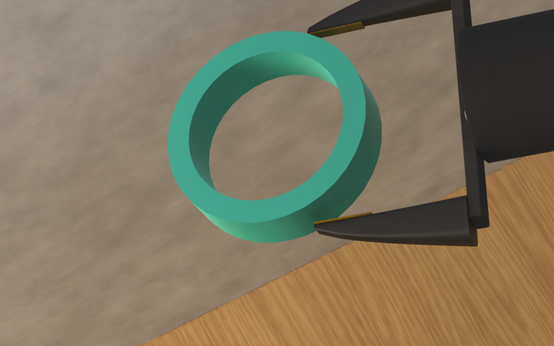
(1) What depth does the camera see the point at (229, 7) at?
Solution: about 121 centimeters
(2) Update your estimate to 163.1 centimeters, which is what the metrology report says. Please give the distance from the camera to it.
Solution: 163.1 centimeters
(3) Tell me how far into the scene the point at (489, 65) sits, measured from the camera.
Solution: about 93.2 centimeters
